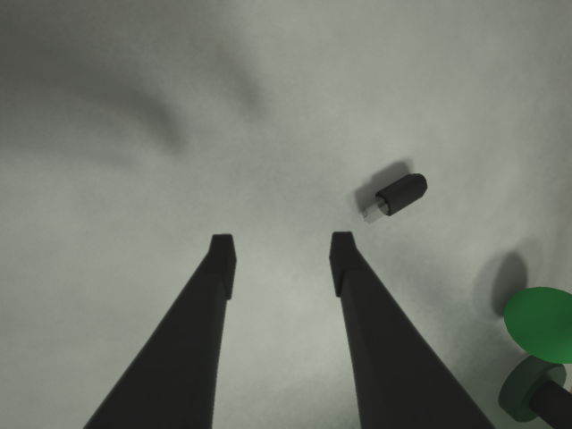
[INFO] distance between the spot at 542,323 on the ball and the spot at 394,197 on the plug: 7.6 in
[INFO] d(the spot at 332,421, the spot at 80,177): 10.8 in
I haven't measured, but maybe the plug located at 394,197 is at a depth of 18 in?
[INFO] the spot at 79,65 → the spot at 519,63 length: 10.7 in
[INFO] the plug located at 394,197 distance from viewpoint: 7.2 in
